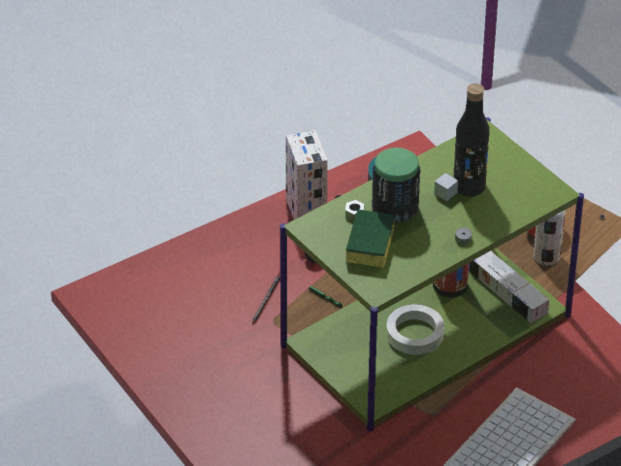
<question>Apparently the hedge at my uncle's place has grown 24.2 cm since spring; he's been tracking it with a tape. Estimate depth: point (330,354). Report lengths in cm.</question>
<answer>I'd say 461 centimeters.</answer>
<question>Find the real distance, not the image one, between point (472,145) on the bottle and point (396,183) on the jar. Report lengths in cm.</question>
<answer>That's roughly 16 centimeters.</answer>
